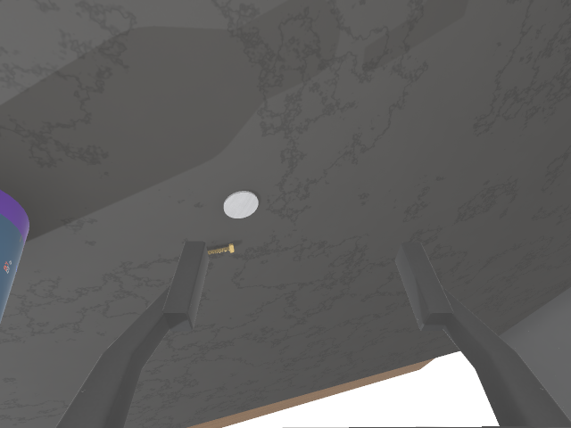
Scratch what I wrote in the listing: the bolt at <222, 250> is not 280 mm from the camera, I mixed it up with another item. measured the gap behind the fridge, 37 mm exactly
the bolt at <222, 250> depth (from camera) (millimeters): 251
